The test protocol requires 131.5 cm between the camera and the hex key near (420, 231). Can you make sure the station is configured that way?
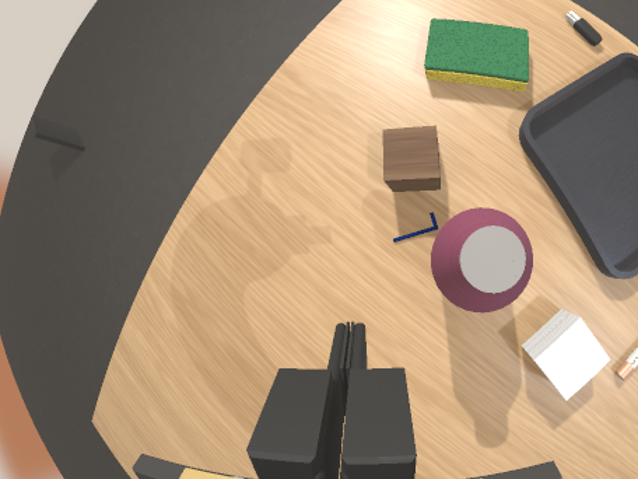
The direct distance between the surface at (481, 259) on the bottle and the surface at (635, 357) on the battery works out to 24.9 cm.
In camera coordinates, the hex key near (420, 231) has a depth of 29.1 cm.
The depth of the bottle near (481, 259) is 13.1 cm.
